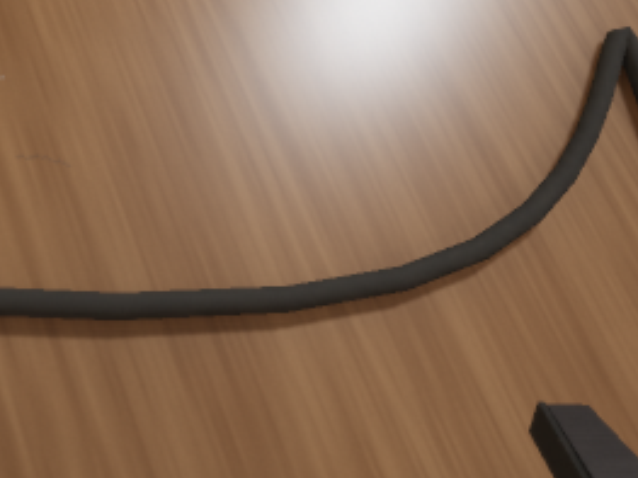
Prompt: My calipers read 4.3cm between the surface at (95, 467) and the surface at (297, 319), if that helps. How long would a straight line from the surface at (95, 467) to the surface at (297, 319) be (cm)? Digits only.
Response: 4.3

